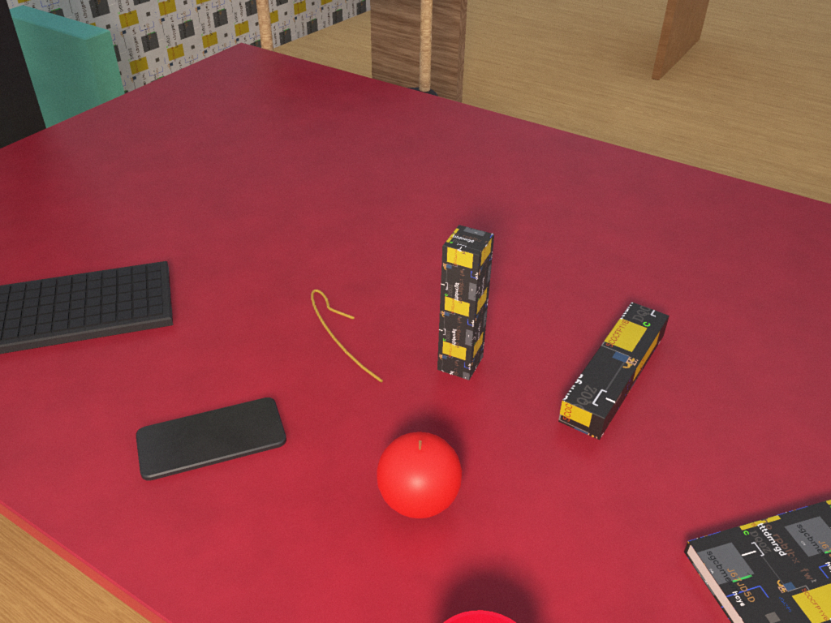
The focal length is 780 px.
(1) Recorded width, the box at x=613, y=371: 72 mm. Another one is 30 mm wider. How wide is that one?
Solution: 102 mm
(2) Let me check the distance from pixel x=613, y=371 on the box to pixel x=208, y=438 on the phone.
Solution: 600 mm
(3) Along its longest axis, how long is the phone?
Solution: 200 mm
